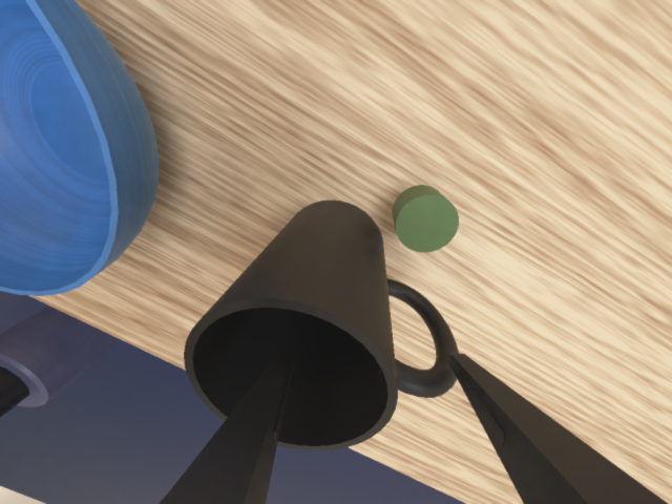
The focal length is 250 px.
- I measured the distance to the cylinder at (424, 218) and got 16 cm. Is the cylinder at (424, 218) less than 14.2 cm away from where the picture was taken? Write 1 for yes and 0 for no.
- 0
